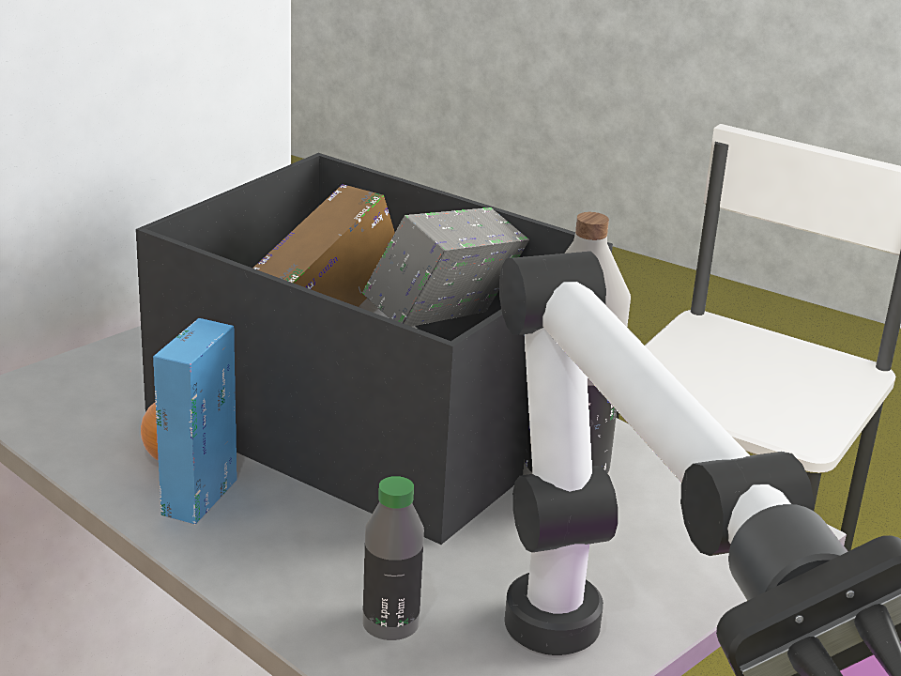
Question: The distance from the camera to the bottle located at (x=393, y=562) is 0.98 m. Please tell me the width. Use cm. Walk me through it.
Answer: Depth ≈ 98.0 cm (your figure)
Opposite edges: (364, 557), (421, 559)
Size in pixels = √((421 - 364)² + (559 - 557)²) = 57 px
Focal length ≈ 1460 px
True size = depth × size in pixels / focal length = 98.0 × 57 / 1460 = 3.8 cm
